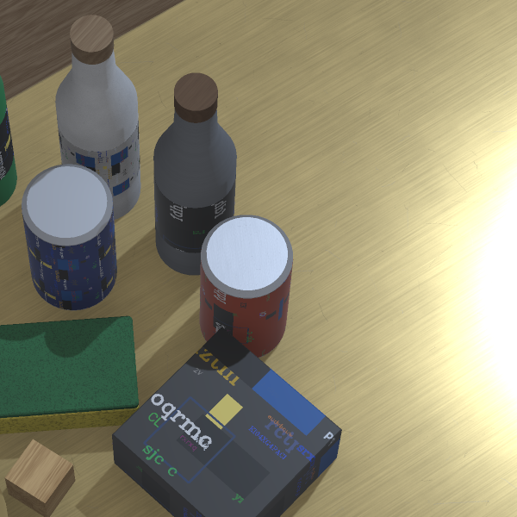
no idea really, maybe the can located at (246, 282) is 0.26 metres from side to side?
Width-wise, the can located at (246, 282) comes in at 0.06 metres.
